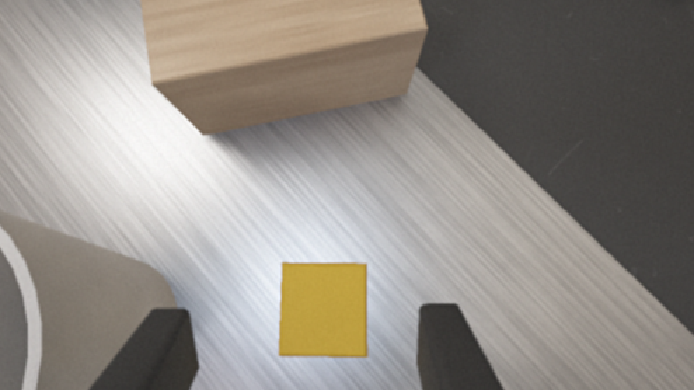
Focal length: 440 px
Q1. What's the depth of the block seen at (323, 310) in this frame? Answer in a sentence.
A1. The block seen at (323, 310) sits 0.171 m from the camera.

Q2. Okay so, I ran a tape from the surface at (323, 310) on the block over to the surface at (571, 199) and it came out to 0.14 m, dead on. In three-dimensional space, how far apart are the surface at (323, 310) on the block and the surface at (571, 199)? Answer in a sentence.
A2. The Euclidean distance from the surface at (323, 310) on the block to the surface at (571, 199) measures 0.14 m.

